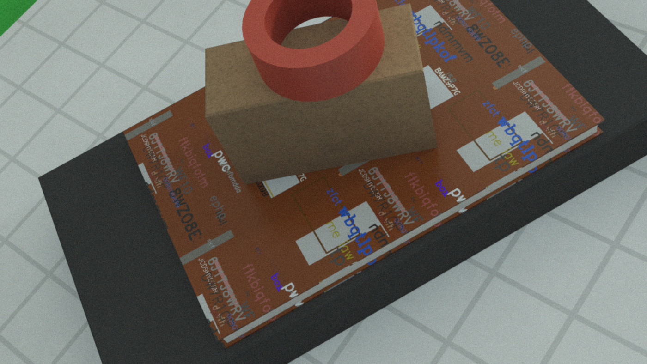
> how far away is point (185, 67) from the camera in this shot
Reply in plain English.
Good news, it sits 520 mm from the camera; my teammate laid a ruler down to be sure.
Relative to the camera, point (185, 67) sits at a depth of 520 mm.
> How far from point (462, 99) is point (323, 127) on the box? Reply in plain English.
In the real scene, point (323, 127) on the box and point (462, 99) are separated by 80 mm, point to point.
